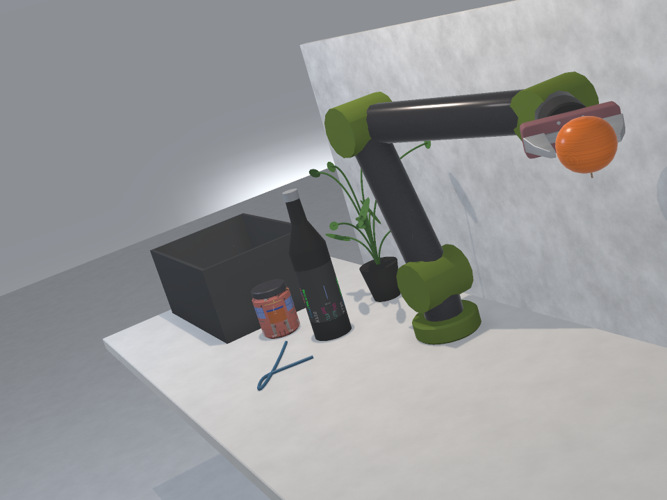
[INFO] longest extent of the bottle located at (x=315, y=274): 0.31 m
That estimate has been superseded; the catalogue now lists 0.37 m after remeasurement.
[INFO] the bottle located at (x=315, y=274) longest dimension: 0.37 m
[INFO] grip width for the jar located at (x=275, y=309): 0.09 m
